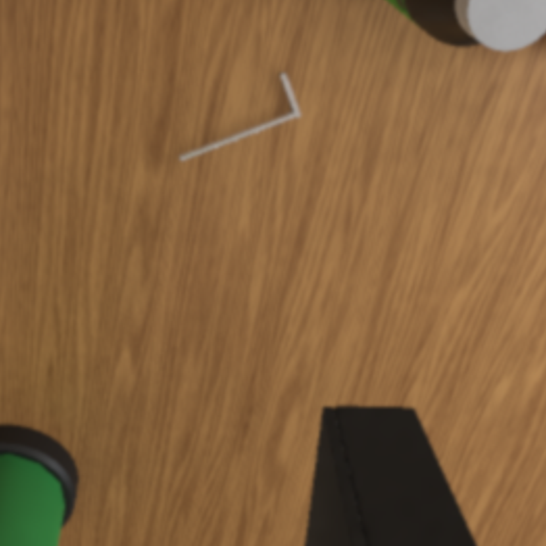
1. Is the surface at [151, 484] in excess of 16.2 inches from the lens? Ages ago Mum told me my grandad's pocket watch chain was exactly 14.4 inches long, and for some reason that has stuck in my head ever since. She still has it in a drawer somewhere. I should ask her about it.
yes
